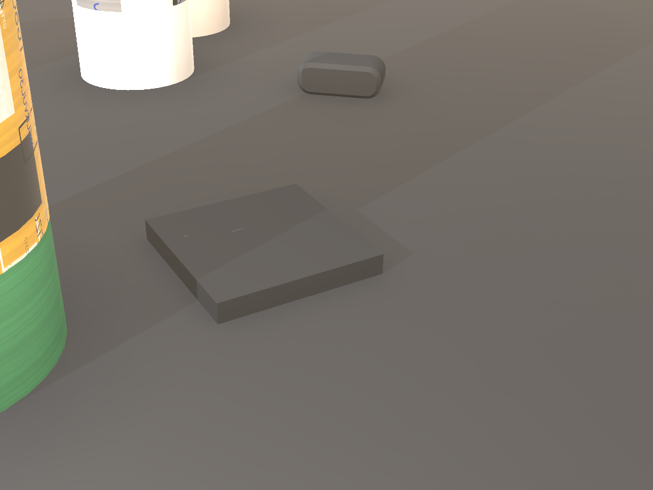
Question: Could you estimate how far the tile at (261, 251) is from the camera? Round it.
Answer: About 31 centimeters.

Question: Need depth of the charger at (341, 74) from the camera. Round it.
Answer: About 45 centimeters.

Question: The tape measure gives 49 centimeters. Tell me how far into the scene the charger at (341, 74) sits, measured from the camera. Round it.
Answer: 49 centimeters.

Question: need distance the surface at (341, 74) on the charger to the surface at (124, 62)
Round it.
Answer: About 12 centimeters.

